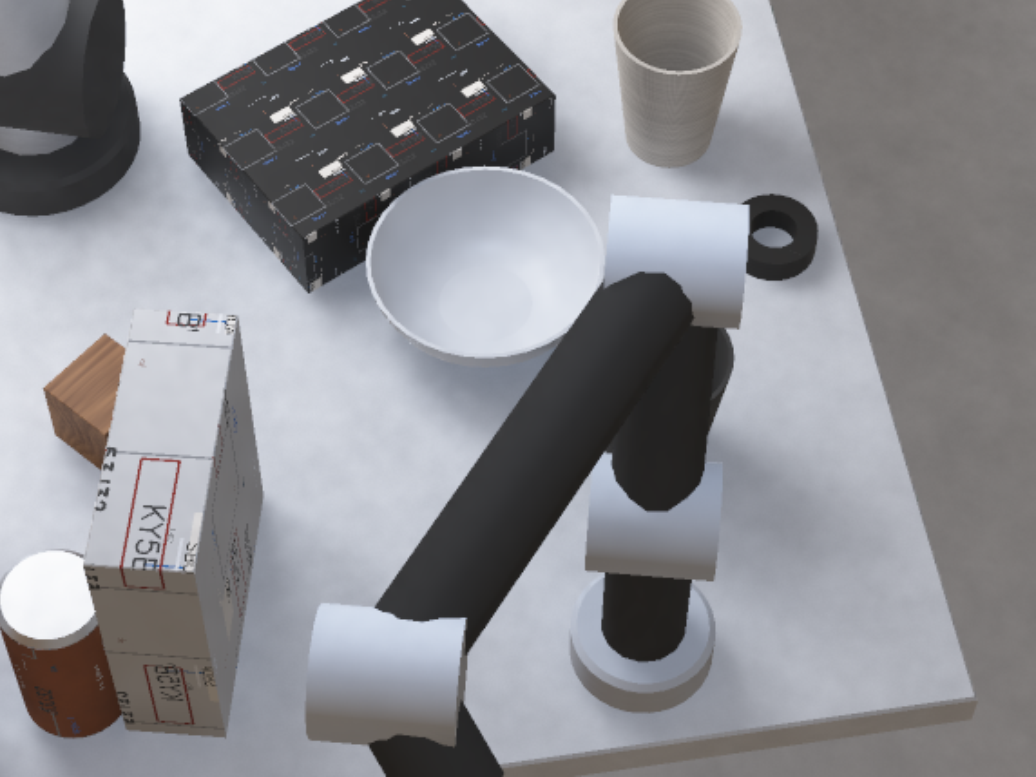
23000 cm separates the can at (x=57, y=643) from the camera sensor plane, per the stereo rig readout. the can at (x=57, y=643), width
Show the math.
23000 cm can't be right, so I'll go by the picture.
Distance ≈ 147.9 cm
Opposite edges: (9, 656), (101, 634)
Span in the image = √((101 − 9)² + (656 − 634)²) = 95 px
Focal length ≈ 2570 px
Real span = distance × span in the image ÷ focal length = 147.9 × 95 ÷ 2570 = 5.5 cm
